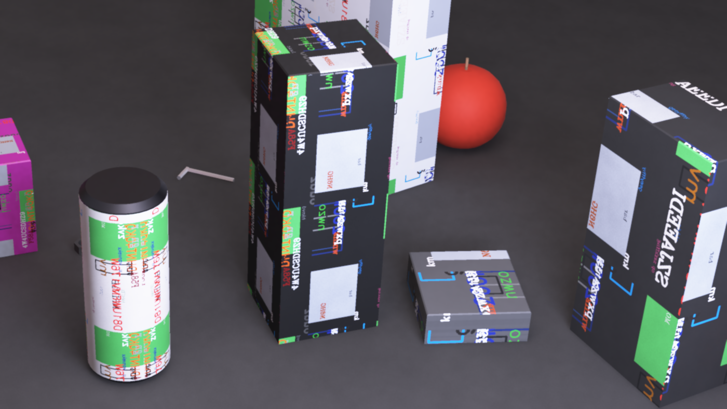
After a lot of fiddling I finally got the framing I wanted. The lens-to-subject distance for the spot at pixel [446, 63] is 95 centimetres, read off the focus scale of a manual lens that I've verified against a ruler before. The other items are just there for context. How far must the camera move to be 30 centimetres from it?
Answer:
65 centimetres
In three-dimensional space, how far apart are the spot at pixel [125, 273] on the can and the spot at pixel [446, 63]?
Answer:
40.9 centimetres
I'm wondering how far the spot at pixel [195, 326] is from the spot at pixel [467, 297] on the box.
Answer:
13.4 centimetres
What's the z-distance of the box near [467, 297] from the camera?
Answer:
67.5 centimetres
